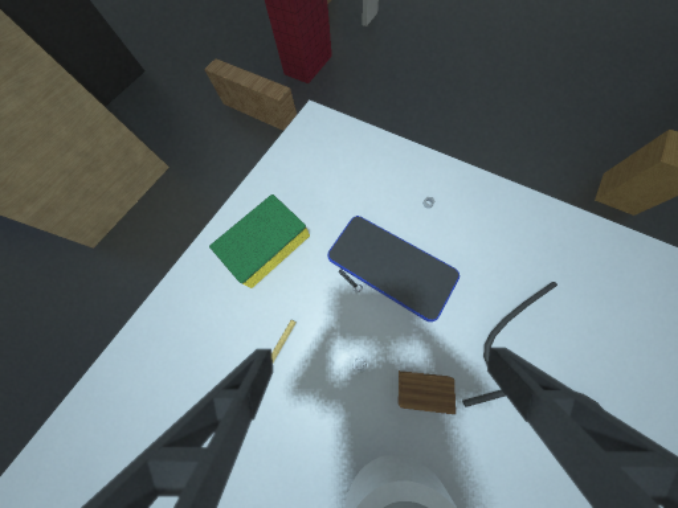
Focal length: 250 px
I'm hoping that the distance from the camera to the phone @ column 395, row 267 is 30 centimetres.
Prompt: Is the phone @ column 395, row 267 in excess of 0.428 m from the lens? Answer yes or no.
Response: no

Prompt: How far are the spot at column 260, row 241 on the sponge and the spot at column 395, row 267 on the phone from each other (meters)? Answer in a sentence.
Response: The vector from the spot at column 260, row 241 on the sponge to the spot at column 395, row 267 on the phone has a length of 0.159 m.

